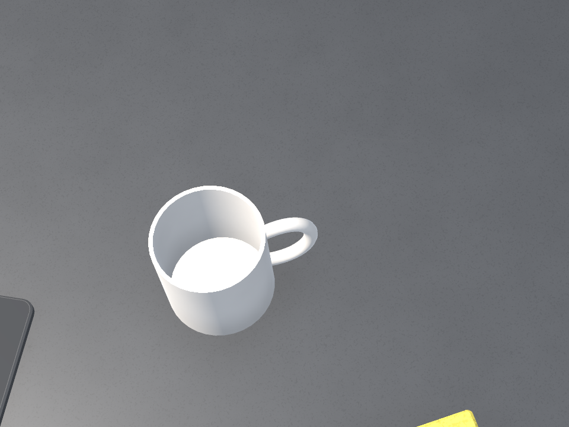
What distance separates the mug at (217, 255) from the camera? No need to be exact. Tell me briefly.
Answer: Its depth is about 84 centimetres.
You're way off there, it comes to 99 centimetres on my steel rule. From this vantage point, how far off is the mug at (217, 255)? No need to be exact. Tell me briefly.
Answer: The depth is 99 centimetres.
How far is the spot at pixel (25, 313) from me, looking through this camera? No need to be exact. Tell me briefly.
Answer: The depth is 97 centimetres.
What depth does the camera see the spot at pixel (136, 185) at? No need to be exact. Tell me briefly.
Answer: 103 centimetres.
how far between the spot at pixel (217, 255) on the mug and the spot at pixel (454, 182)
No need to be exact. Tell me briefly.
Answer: It comes to 23 centimetres.
